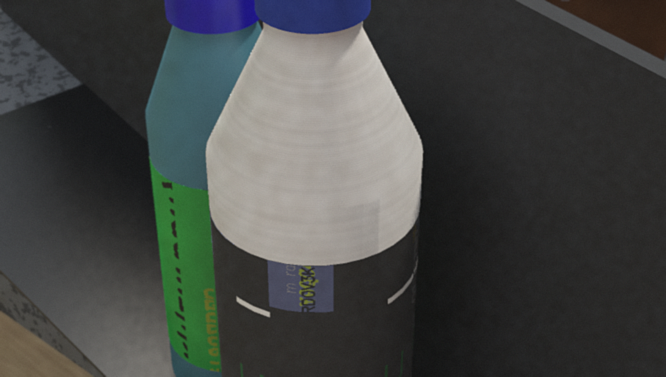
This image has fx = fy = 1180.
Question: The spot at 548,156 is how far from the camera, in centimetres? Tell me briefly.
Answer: Close to 32.7cm.

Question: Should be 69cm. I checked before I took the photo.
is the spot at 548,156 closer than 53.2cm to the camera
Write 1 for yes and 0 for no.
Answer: 0

